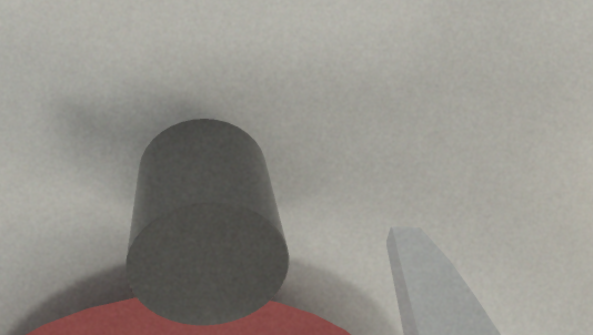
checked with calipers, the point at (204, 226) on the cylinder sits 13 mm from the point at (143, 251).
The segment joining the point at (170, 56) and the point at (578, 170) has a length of 119 mm.
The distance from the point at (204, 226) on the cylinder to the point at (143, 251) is 13 mm.
